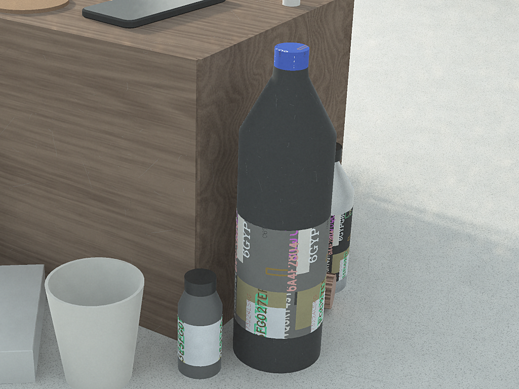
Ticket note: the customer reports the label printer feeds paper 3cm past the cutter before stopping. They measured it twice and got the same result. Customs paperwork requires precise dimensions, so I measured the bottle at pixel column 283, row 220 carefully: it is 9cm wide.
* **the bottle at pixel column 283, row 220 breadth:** 9cm
